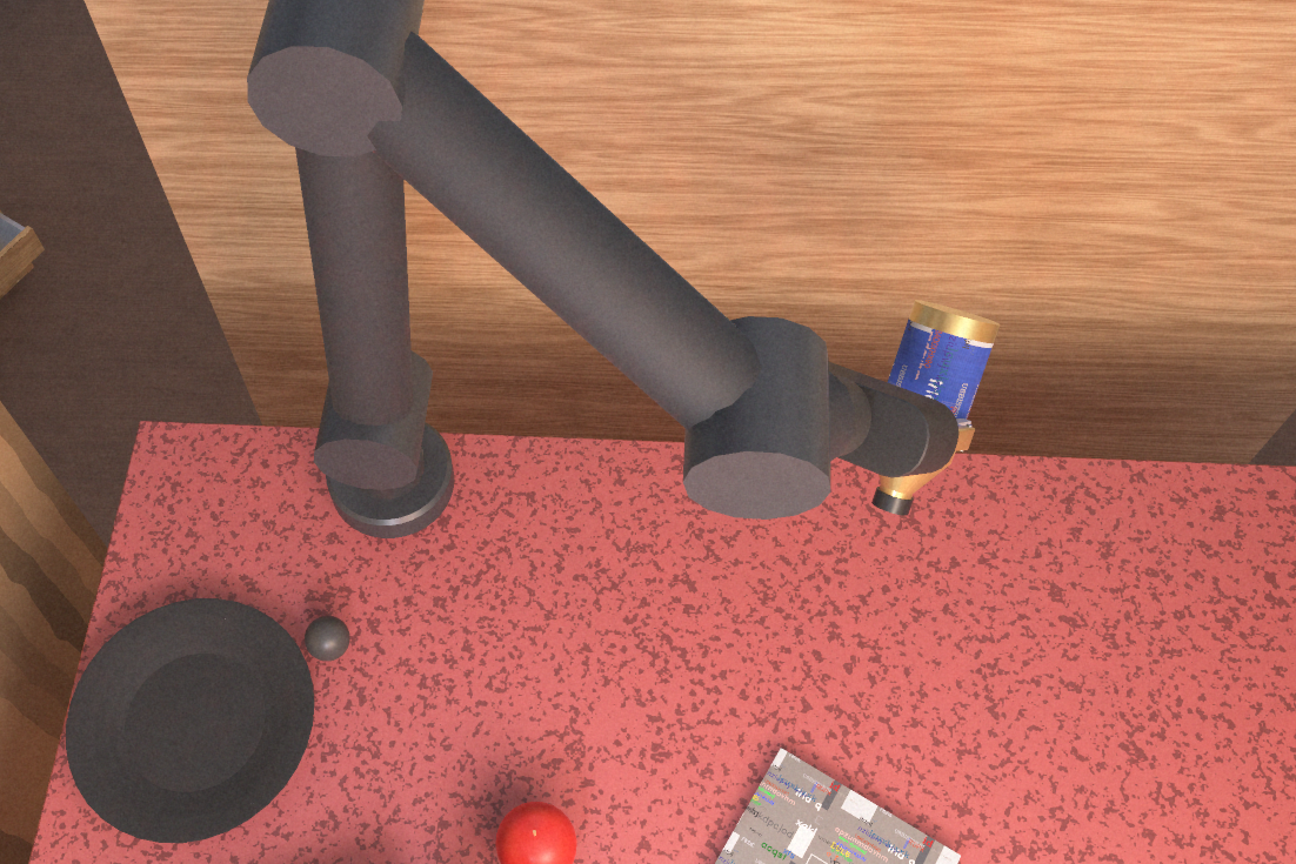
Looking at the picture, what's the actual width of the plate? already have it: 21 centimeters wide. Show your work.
True span = 21.0 cm (given)
Answer: 21.0 cm
